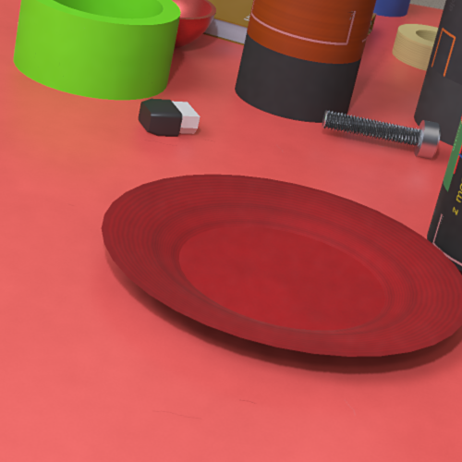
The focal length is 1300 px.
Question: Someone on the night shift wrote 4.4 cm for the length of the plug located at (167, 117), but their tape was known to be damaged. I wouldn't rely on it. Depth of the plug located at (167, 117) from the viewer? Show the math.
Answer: Physical size ≈ 3.5 cm
Edge pixels: (139, 117), (199, 117)
Apparent size = 199 - 139 = 60 px
Distance = focal length × physical size / apparent size = 1300 × 3.5 / 60 = 75.8 cm
